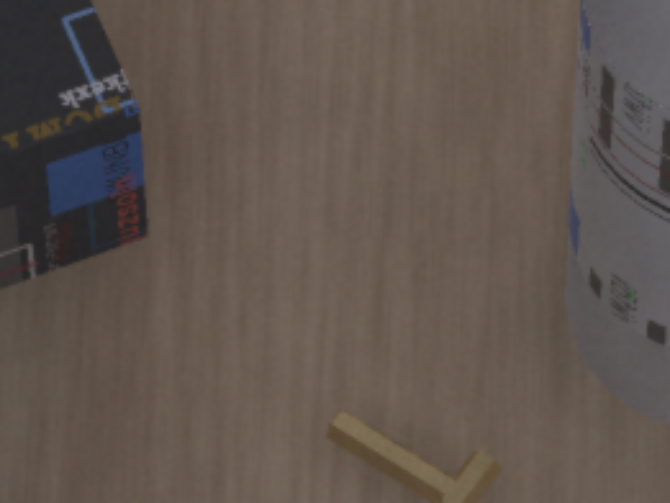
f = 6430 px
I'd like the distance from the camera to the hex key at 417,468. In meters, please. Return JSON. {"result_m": 1.55}
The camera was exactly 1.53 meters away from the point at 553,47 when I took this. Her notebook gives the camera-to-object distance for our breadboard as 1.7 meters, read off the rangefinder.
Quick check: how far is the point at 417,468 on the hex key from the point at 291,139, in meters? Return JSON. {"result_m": 0.1}
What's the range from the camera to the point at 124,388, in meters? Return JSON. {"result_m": 1.49}
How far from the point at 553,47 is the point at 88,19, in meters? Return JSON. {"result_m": 0.13}
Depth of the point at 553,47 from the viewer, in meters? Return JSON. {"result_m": 1.53}
